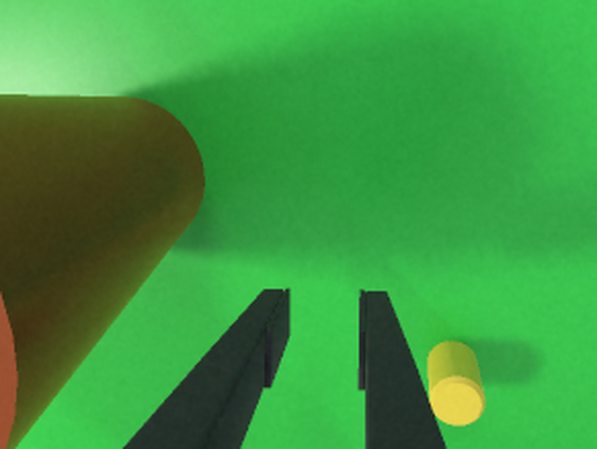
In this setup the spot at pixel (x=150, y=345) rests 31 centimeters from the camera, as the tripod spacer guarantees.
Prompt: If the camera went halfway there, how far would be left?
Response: 15.5 centimeters

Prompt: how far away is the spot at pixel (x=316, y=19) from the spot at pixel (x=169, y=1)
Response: Approx. 7.4 centimeters

